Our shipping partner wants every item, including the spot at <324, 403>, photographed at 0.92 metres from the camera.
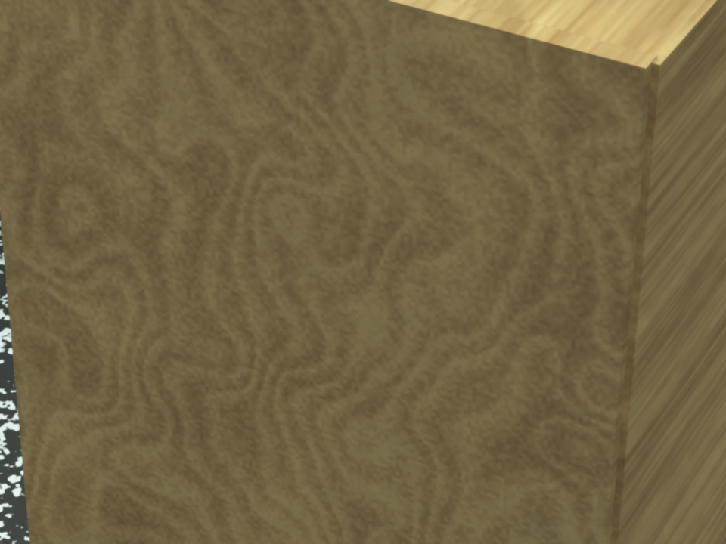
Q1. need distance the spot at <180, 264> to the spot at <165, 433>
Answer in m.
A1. About 0.104 metres.

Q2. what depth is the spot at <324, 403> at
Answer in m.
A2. About 1.136 metres.

